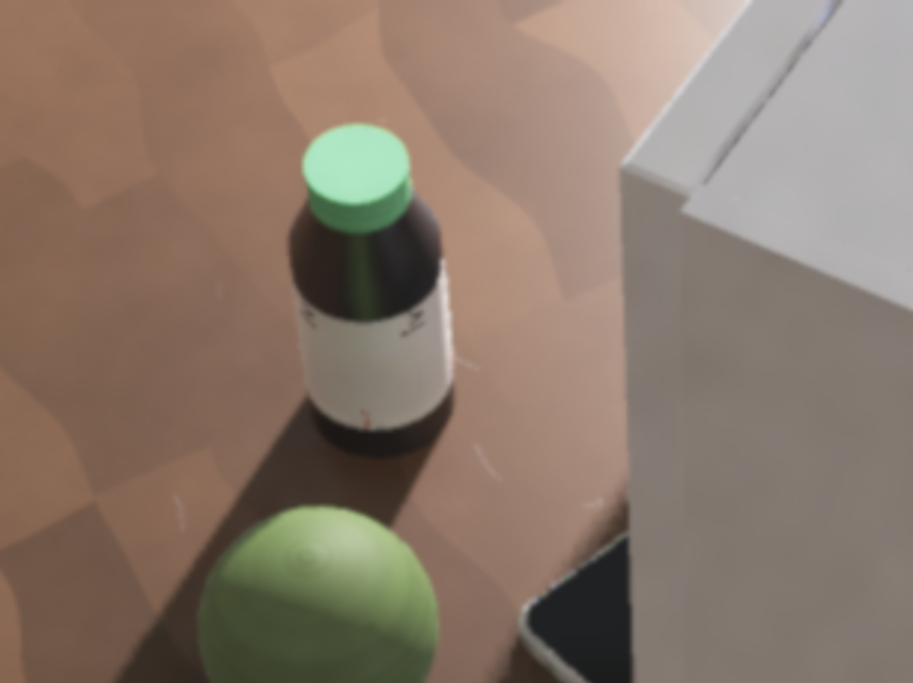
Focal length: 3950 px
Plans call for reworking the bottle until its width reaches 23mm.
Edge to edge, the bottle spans 43mm.
